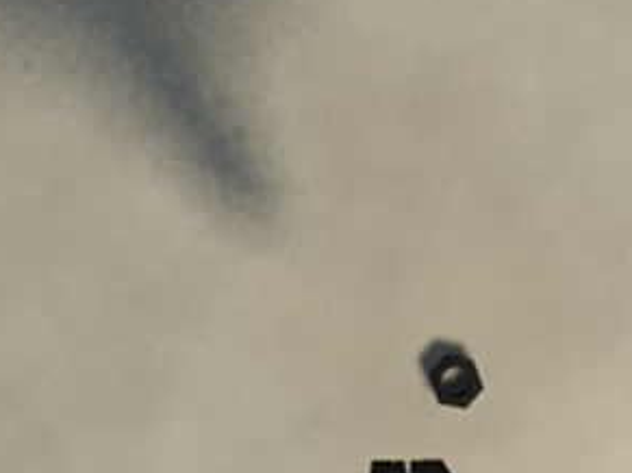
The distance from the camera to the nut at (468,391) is 22 cm.
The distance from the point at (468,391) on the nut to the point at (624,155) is 9 cm.
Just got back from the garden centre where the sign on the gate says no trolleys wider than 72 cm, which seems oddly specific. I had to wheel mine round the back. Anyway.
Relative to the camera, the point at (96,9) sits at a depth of 24 cm.
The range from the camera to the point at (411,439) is 22 cm.
